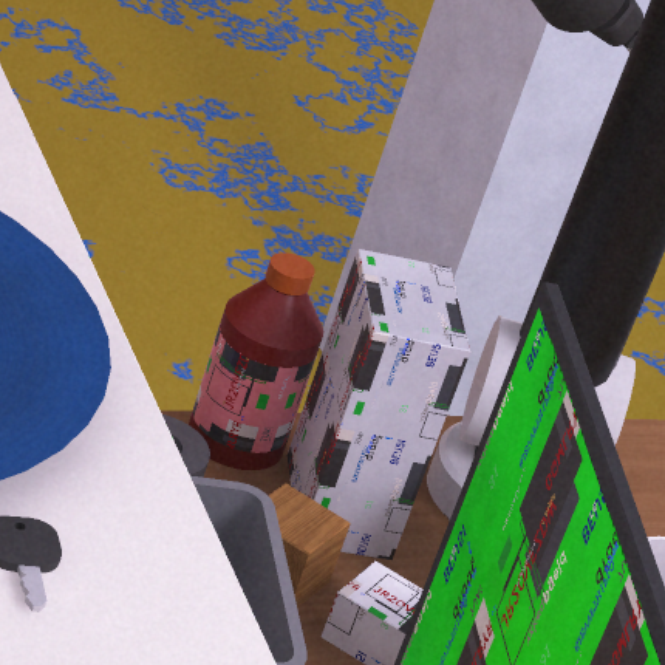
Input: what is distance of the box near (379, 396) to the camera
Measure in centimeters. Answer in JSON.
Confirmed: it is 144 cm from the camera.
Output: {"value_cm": 144}
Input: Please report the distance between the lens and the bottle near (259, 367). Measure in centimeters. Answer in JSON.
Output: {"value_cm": 149.5}
